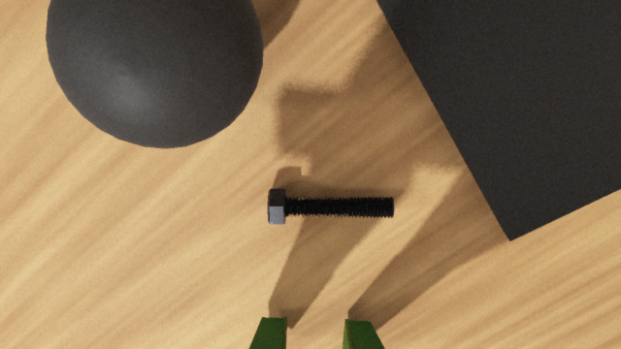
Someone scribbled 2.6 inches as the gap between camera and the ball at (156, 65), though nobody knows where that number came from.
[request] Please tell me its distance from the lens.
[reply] about 2.9 inches
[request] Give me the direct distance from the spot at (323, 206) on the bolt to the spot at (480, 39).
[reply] about 2.2 inches
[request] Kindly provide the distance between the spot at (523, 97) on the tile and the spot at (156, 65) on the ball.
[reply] about 3.3 inches
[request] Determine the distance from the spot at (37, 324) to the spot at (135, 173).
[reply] about 2.7 inches
